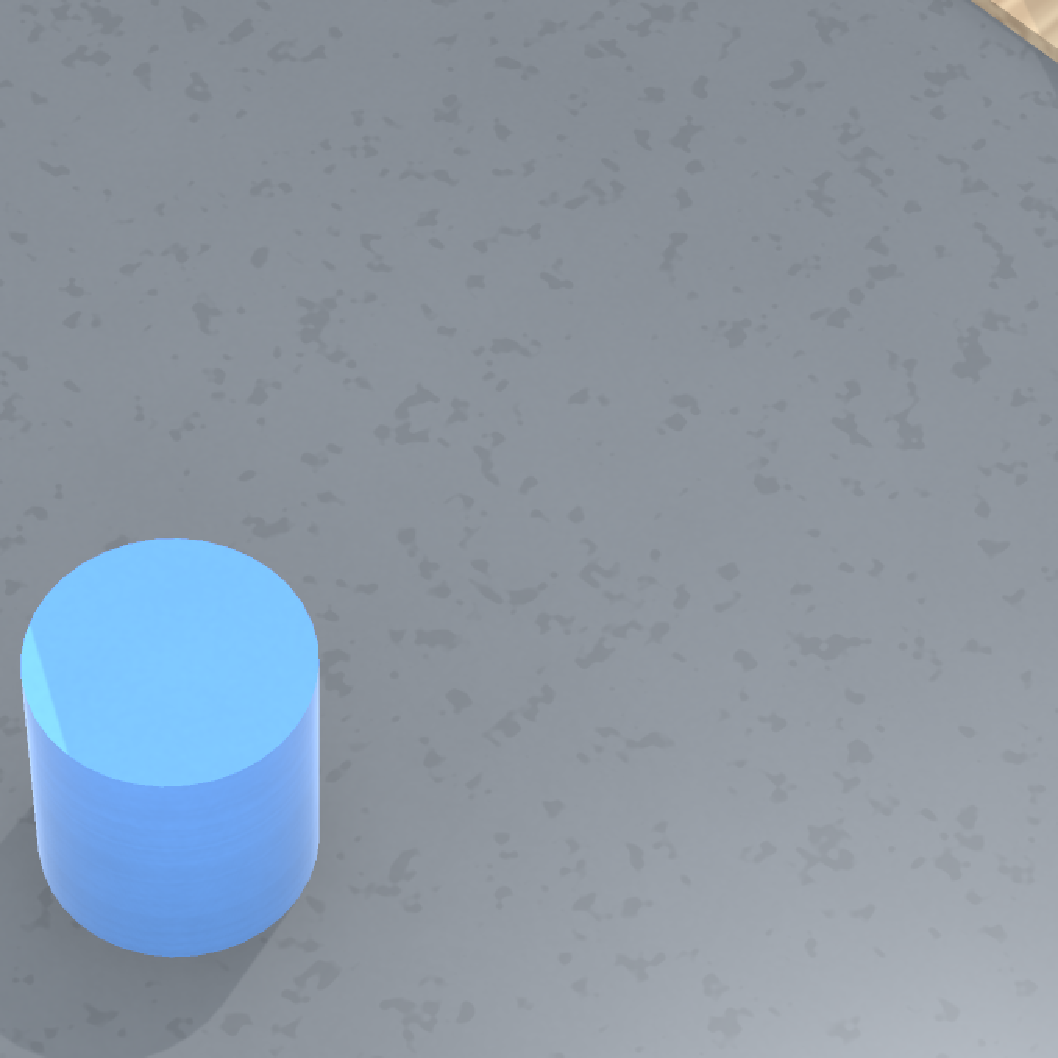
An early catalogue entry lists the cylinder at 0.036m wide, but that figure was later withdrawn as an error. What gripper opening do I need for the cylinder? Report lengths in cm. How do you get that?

Distance ~ 37.2 cm
Edges: (30, 754), (318, 741)
Span in the image = sqrt((318 - 30)**2 + (754 - 741)**2) = 288 px
Focal length ~ 4560 px
Real span = distance * span in the image / focal length = 37.2 * 288 / 4560 = 2.3 cm
